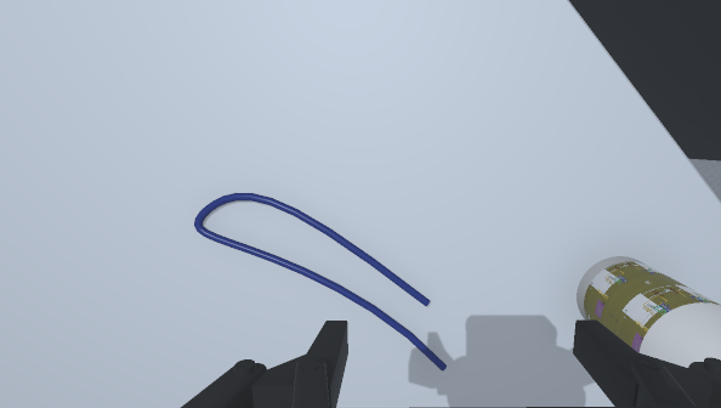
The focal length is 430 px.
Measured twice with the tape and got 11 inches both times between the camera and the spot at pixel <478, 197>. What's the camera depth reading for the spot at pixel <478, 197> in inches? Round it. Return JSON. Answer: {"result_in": 11}
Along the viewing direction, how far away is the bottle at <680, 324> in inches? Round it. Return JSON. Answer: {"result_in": 7}
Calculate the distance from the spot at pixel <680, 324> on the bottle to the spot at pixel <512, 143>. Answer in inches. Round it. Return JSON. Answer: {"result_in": 6}
